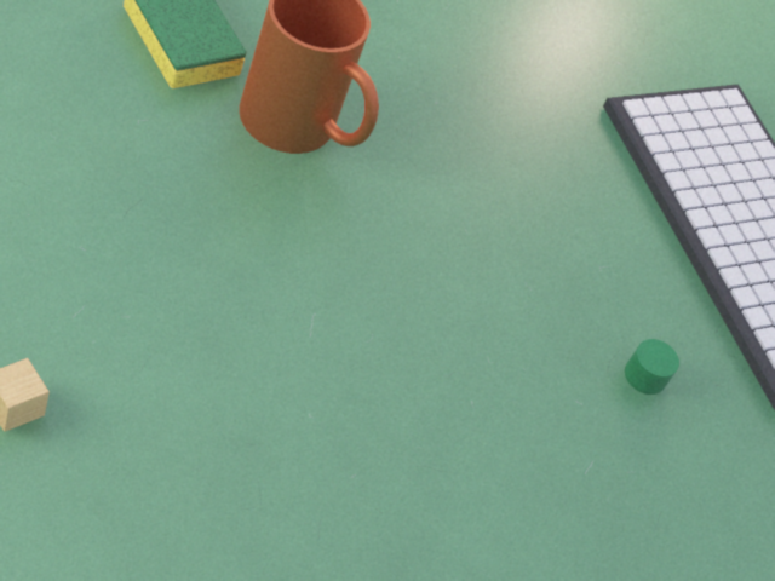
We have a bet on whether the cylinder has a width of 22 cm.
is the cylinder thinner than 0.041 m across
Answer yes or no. yes
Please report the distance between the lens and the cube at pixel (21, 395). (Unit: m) 1.015 m
